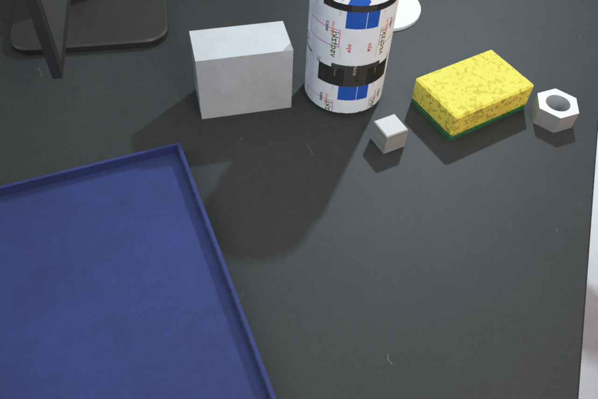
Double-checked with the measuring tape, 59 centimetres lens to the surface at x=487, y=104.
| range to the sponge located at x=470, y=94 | 60 centimetres |
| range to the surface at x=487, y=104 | 59 centimetres |
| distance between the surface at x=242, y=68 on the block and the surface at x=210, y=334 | 25 centimetres |
